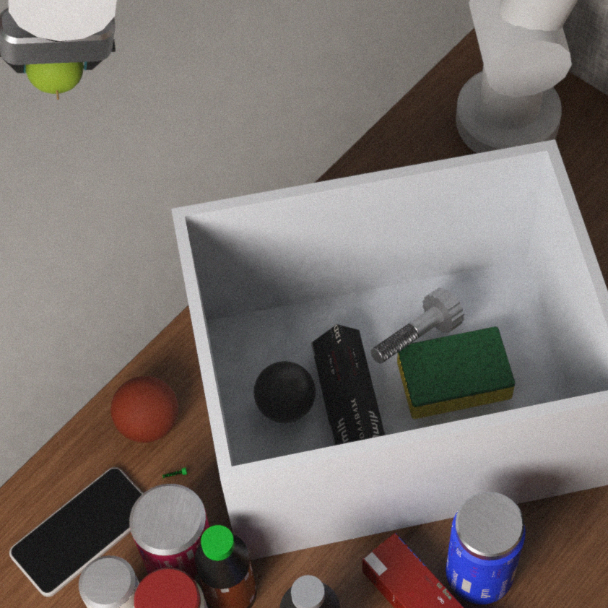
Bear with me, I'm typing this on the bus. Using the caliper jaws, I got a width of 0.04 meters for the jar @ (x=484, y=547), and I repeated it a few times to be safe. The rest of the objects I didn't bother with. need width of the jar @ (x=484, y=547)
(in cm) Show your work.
Real size = 4.0 cm (your figure)
So the width is 4.0 cm.
